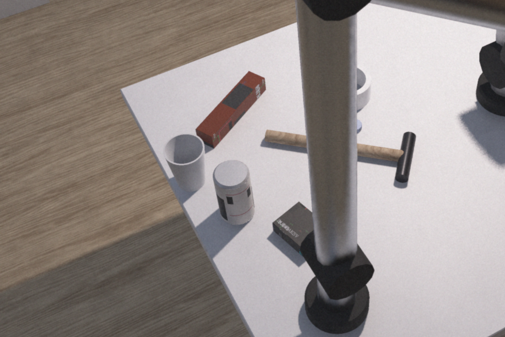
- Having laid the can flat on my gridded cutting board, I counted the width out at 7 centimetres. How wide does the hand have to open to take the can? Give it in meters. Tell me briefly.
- 0.07 metres wide.
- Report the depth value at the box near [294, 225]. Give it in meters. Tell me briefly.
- 1.63 metres from the camera.
